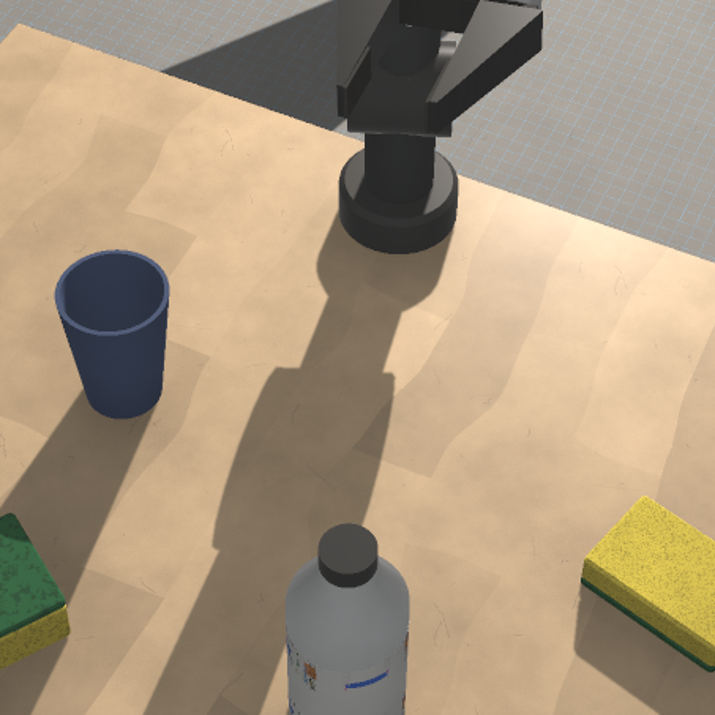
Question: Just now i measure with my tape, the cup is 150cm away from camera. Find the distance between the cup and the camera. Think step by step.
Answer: Depth = 150.0 cm (given)
No estimate is needed, so the answer is 150.0 cm.
